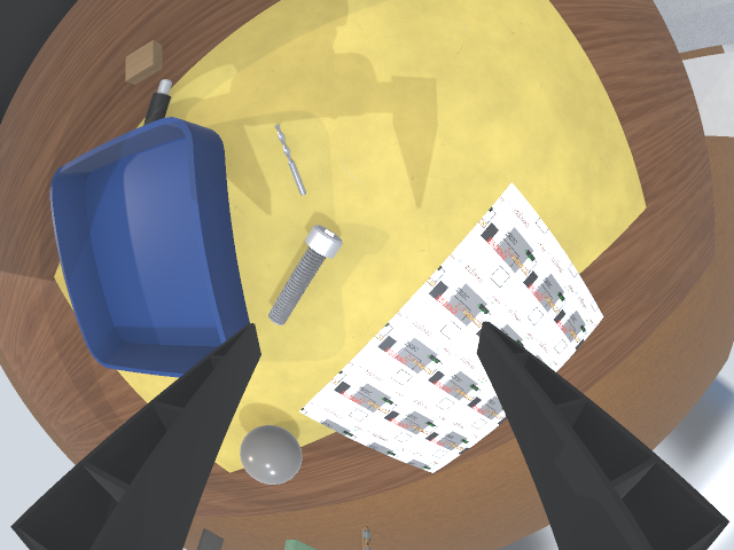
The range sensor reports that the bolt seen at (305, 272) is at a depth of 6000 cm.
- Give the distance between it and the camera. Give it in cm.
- 6000 cm can't be right. It looks like about 20.5 cm.
